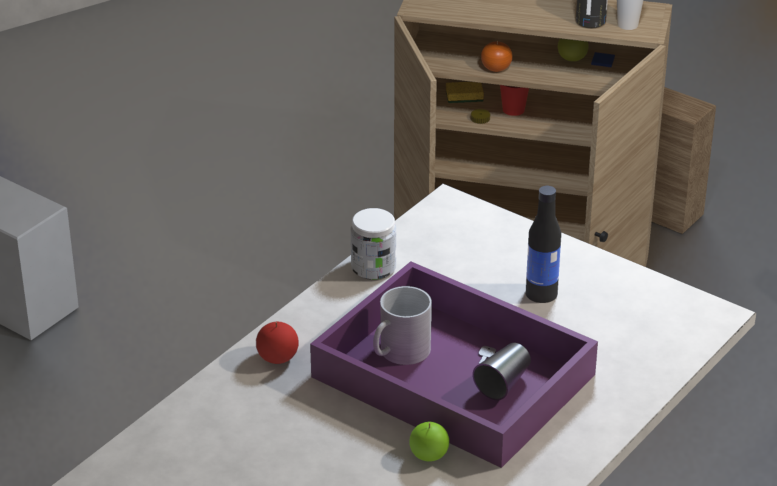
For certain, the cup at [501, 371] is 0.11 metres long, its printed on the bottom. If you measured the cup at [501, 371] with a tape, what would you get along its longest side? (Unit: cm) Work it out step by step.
Physical size ≈ 11.0 cm (given)
Answer: 11.0 cm
